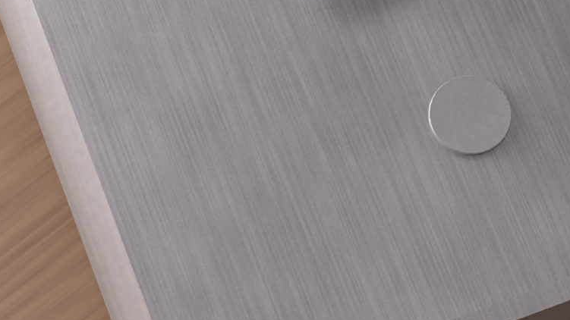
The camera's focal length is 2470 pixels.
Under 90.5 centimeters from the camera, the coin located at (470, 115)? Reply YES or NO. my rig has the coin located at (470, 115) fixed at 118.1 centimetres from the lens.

NO

